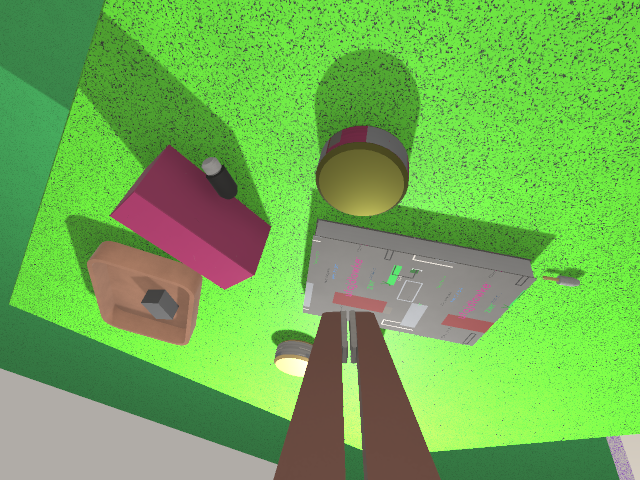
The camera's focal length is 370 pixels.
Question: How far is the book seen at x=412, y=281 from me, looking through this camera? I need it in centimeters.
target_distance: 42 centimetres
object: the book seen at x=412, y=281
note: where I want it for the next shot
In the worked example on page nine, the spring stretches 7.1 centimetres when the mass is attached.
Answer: 44.2

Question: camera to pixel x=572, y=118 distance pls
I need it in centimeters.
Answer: 29.8

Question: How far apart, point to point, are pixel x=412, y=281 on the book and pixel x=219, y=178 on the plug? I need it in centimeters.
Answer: 24.9

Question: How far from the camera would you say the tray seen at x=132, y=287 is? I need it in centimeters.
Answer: 61

